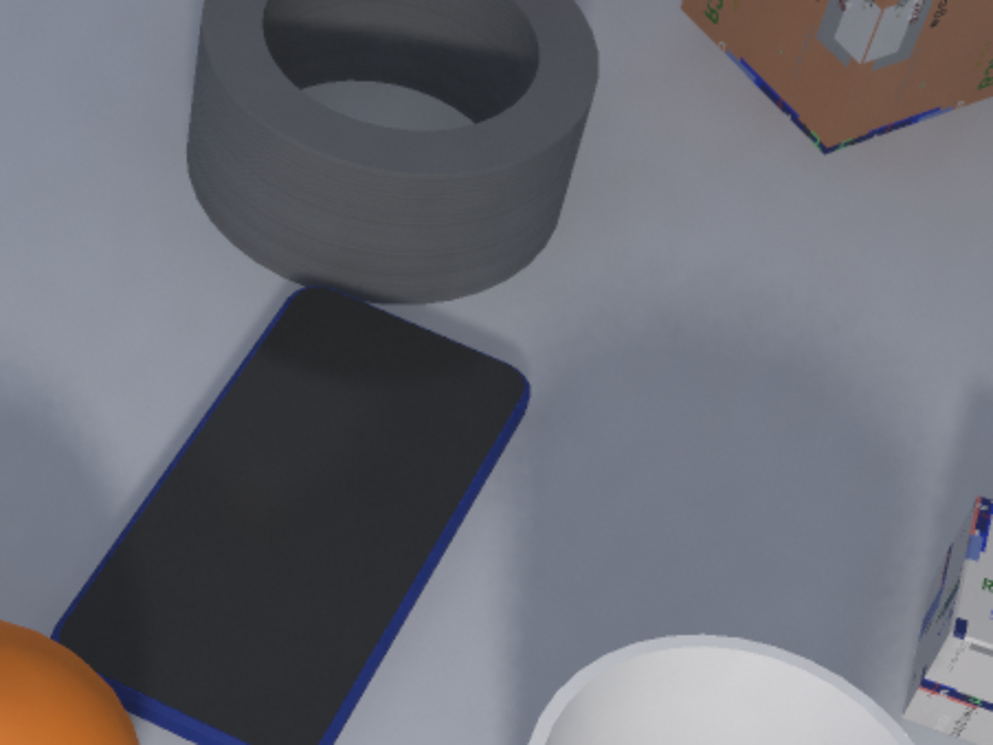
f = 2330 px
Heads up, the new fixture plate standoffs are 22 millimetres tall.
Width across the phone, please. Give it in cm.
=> 7.1
